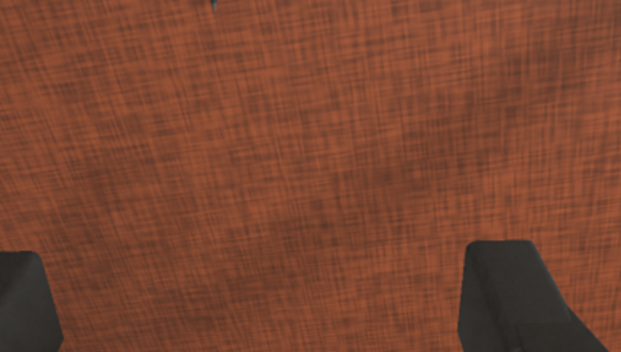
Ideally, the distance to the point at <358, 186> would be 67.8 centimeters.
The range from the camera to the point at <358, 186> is 63 centimeters.
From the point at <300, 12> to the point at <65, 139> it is 26.5 centimeters.
